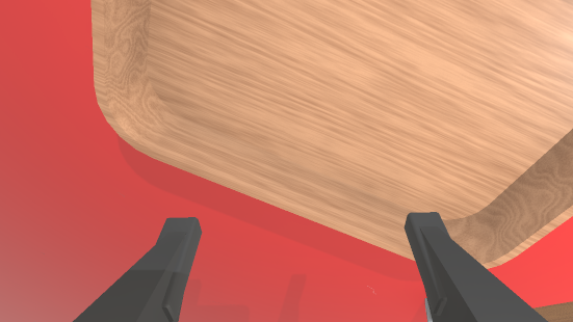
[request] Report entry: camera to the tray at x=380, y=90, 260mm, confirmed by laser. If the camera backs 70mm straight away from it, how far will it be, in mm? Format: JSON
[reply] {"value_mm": 330}
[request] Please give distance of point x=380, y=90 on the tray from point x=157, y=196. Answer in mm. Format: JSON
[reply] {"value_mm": 291}
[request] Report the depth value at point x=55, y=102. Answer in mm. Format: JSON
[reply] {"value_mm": 345}
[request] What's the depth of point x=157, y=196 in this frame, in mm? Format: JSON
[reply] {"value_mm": 403}
